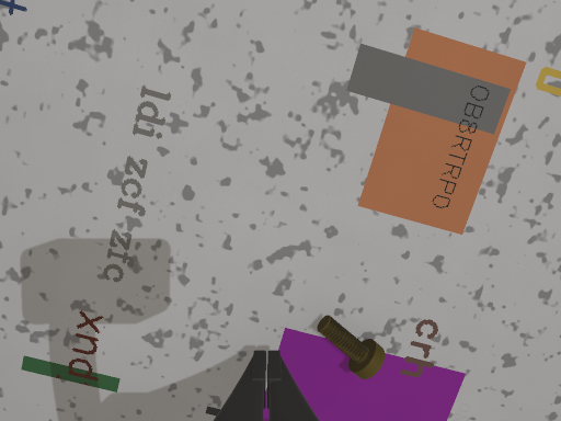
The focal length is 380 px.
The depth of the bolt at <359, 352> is 15cm.
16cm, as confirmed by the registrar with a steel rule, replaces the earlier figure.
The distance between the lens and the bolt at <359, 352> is 16cm.
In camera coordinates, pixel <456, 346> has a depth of 17cm.
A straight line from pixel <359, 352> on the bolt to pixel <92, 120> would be 15cm long.
